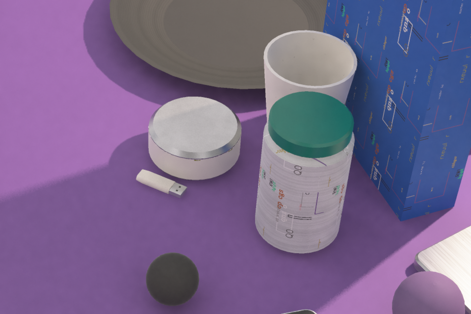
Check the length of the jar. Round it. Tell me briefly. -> I'd put the jar at 5 in.
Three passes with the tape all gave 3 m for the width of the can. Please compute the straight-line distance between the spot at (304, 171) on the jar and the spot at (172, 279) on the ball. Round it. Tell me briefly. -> The distance is about 5 in.
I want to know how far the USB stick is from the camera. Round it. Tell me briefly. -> The USB stick sits about 38 in away.
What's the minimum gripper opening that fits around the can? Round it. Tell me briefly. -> Roughly 3 in. The 3 m figure must have the wrong number or unit.
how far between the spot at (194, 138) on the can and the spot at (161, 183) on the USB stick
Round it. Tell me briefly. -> Approximately 2 in.
